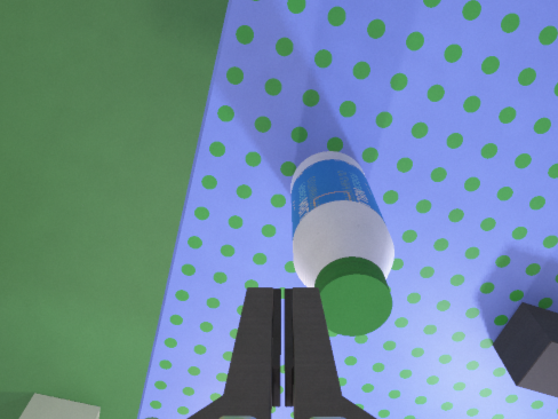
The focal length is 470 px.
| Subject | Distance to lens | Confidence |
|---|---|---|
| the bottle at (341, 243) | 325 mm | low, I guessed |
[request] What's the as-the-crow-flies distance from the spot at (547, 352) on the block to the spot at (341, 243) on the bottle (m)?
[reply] 0.191 metres
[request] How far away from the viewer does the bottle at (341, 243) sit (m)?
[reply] 0.196 metres
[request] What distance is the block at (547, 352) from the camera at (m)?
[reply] 0.296 metres
